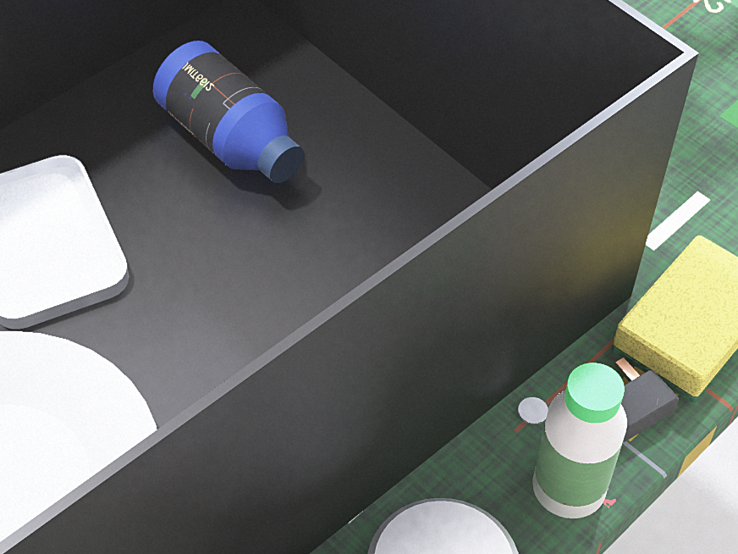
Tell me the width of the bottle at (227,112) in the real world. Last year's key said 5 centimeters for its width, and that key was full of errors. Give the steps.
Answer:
Depth ≈ 97.3 cm
Endpoints: (205, 145), (257, 85)
Span in pixels = √((257 − 205)² + (145 − 85)²) = 79 px
Focal length ≈ 1430 px
Actual span = depth × span in pixels / focal length = 97.3 × 79 / 1430 = 5.4 cm
